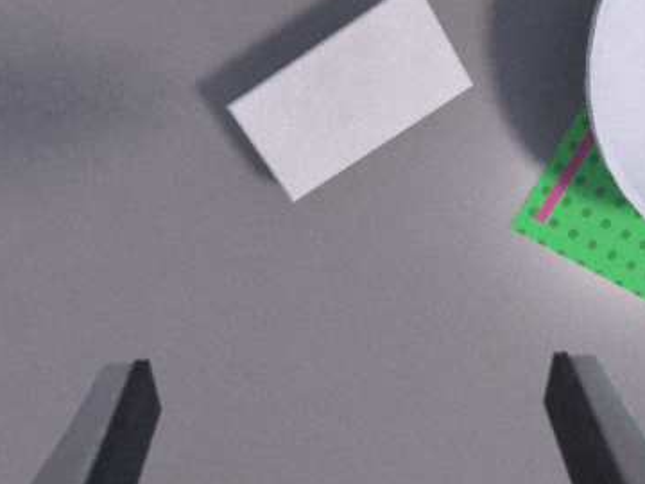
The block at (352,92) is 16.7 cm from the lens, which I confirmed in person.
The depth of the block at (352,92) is 16.7 cm.
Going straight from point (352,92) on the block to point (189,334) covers 9.1 cm.
